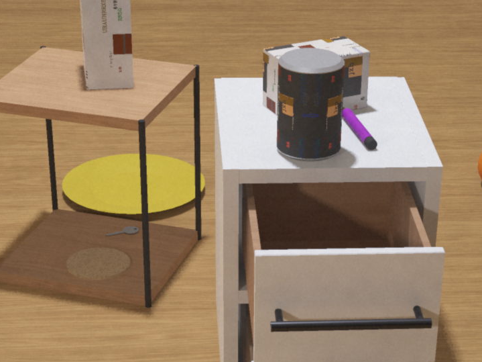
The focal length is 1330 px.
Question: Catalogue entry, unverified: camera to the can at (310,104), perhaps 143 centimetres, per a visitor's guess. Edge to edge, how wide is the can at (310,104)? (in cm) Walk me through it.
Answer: Distance from the camera ≈ 148.7 cm
Endpoints: (277, 103), (341, 105)
Apparent size = √((341 - 277)² + (105 - 103)²) = 64 px
True size = distance from the camera · apparent size / focal length = 148.7 · 64 / 1330 = 7.2 cm
